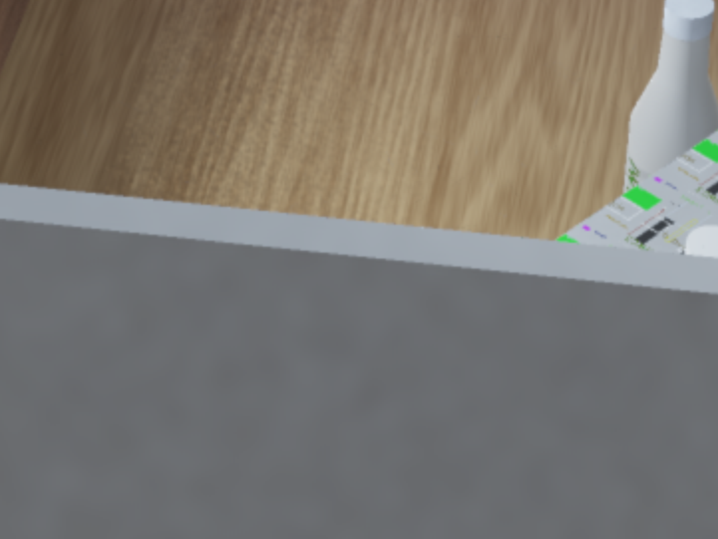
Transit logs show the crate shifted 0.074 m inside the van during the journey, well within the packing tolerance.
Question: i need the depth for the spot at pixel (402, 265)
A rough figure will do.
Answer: 1.05 m.

